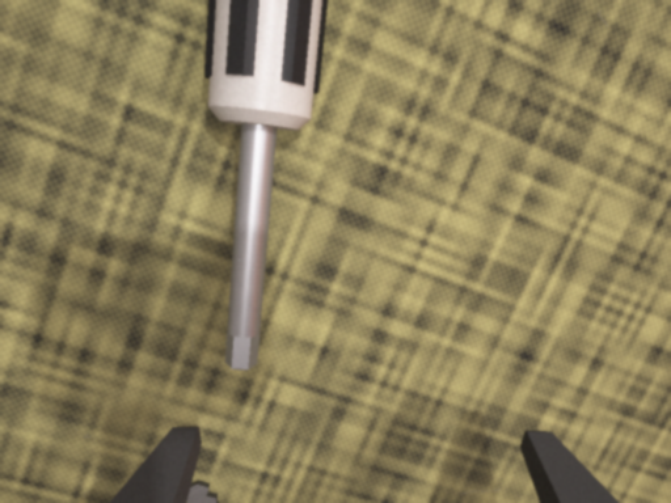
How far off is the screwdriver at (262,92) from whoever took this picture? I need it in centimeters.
Depth: 11 centimeters.
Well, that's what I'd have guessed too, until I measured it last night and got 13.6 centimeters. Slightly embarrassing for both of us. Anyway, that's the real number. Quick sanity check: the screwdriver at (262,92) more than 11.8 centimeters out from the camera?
Yep.
